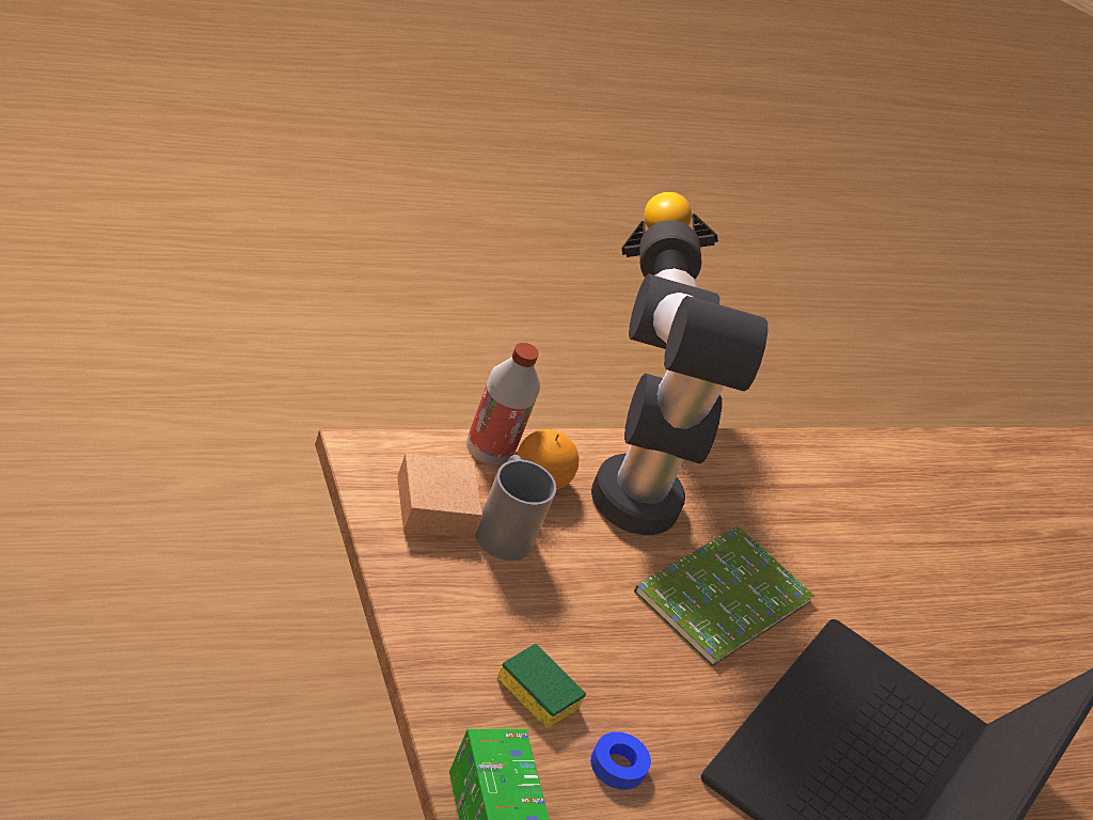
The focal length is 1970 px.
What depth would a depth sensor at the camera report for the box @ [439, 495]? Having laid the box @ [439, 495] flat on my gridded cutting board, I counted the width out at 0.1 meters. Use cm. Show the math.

True size = 10.0 cm (from the question)
Edges: (400, 491), (479, 499)
Apparent size = √((479 - 400)² + (499 - 491)²) = 79 px
Depth = focal length × true size / apparent size = 1970 × 10.0 / 79 = 249.4 cm
